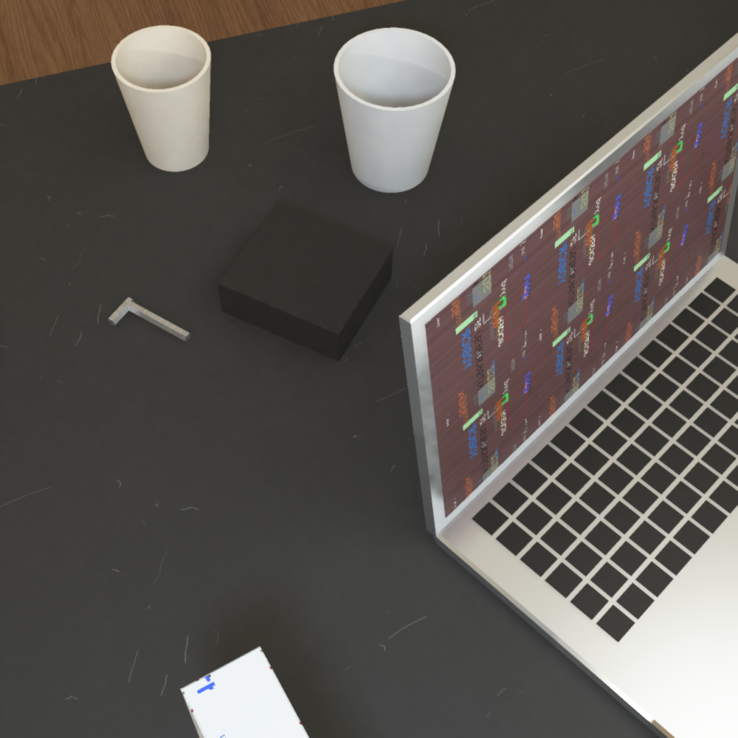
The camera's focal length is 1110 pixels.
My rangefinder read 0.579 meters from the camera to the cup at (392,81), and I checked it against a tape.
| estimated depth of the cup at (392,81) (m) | 0.579 |
